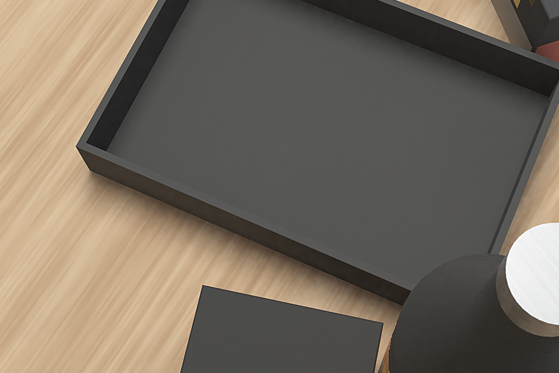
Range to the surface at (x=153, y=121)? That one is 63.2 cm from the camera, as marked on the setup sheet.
63.2 cm
